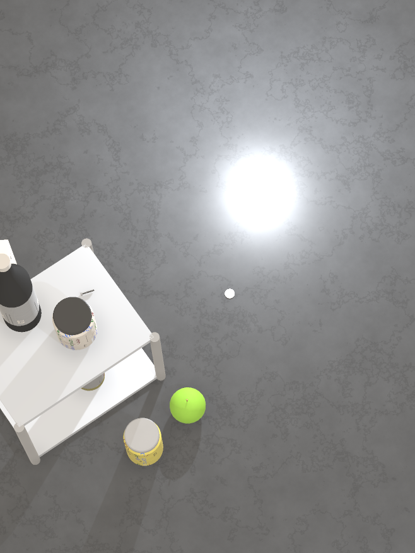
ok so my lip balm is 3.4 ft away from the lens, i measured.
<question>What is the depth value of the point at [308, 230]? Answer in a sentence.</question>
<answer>The point at [308, 230] sits about 12 ft away.</answer>
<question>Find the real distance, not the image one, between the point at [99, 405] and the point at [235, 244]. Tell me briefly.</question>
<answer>Roughly 1.5 ft in a straight line.</answer>
